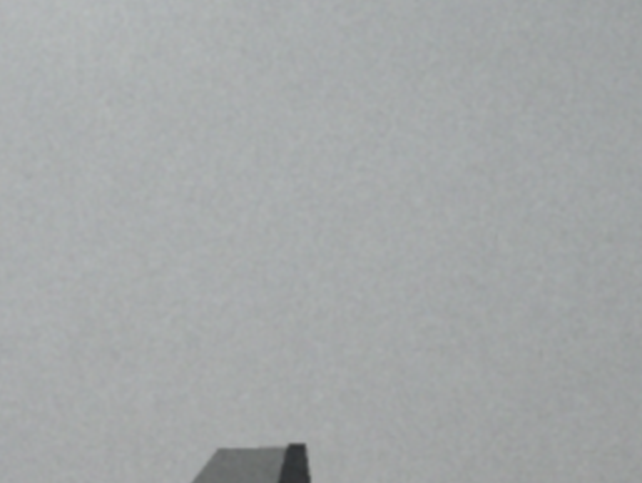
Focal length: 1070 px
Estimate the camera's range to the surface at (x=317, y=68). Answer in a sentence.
Relative to the camera, the surface at (x=317, y=68) sits at a depth of 42.2 cm.
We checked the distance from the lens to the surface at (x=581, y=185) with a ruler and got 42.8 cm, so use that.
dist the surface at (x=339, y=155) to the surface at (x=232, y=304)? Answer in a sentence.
The surface at (x=339, y=155) and the surface at (x=232, y=304) are 8.9 cm apart.
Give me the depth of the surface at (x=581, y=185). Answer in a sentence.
Seen from the camera, the surface at (x=581, y=185) lies at a depth of 42.8 cm.
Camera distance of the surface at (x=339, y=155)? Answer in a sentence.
The surface at (x=339, y=155) is at a depth of 43.9 cm.
